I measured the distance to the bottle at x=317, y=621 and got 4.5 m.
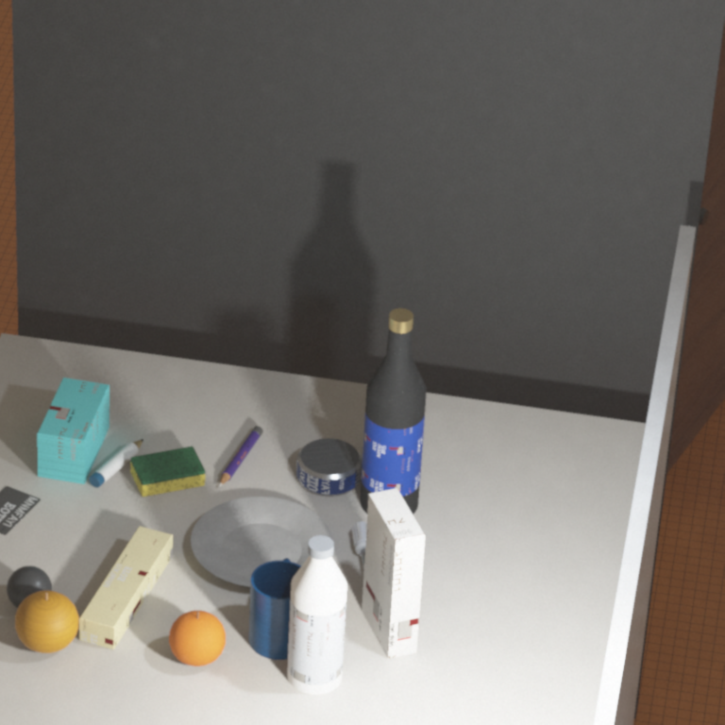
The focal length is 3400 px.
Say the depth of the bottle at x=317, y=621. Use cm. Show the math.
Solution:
Distance ≈ 450.0 cm (your figure)
Answer: 450.0 cm
